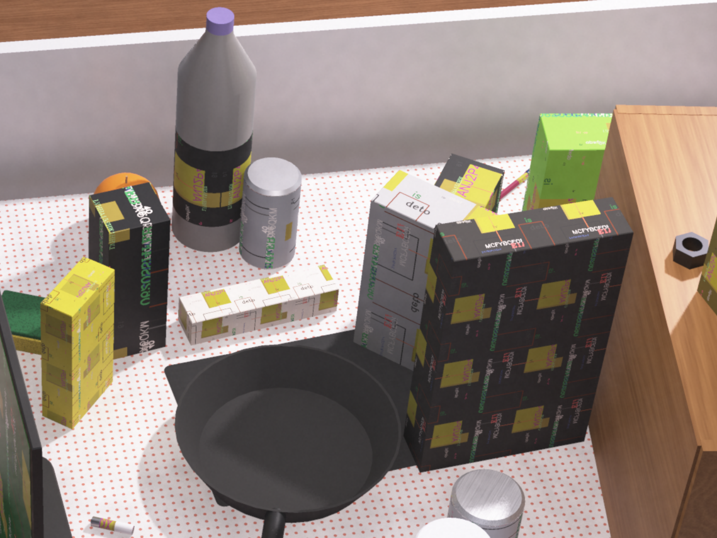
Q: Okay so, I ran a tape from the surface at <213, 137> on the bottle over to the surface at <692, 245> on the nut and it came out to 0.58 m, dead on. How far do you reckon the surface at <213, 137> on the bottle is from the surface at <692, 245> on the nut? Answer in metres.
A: 0.58
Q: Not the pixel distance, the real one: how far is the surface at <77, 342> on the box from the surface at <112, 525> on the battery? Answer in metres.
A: 0.19
